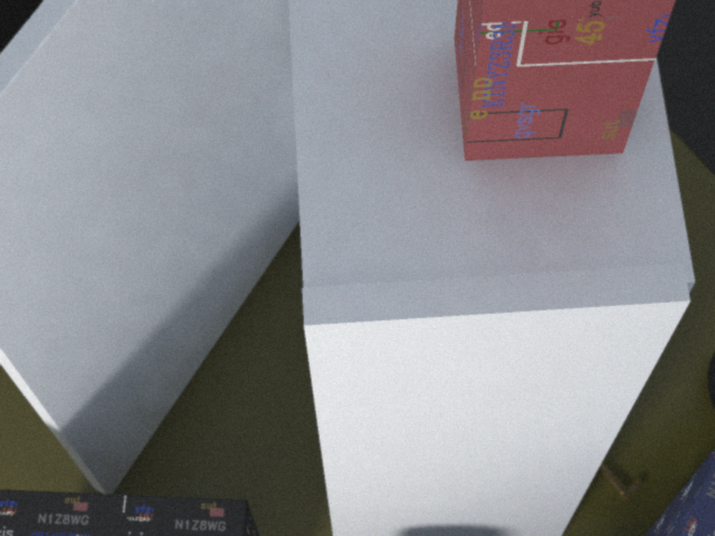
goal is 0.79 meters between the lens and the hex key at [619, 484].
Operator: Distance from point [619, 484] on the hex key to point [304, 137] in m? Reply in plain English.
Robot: Somewhere around 0.543 meters.
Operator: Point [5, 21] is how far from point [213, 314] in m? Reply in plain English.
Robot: Roughly 0.329 meters.
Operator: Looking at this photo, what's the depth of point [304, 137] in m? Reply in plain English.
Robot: Somewhere near 0.615 meters.
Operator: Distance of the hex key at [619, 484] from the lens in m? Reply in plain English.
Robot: 1.058 meters, roughly.
